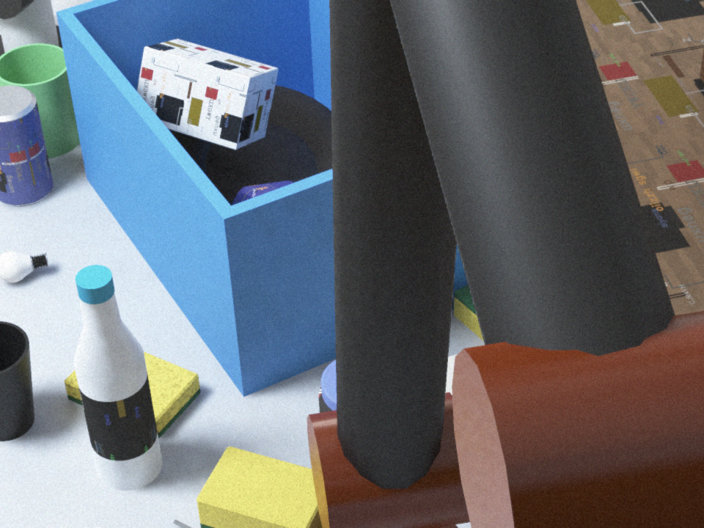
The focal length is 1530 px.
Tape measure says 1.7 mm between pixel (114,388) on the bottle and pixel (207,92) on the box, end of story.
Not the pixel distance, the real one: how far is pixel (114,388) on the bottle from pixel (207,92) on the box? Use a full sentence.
About 382 mm, going by the photo. Is 1.7 mm a typo?
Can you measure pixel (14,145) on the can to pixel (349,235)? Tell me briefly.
~792 mm
